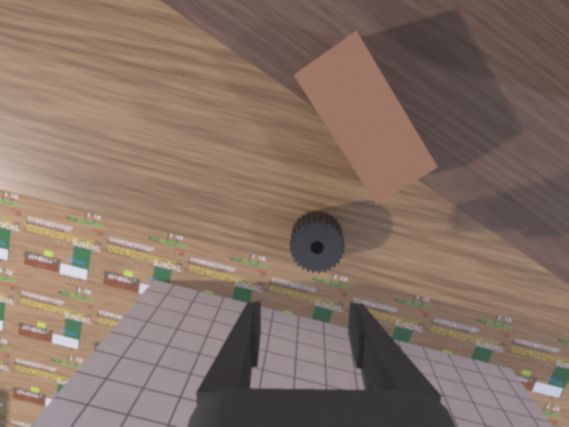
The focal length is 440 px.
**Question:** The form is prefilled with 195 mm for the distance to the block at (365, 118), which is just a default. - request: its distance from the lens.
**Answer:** roughly 200 mm

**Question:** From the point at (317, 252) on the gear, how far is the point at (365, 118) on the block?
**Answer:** roughly 78 mm

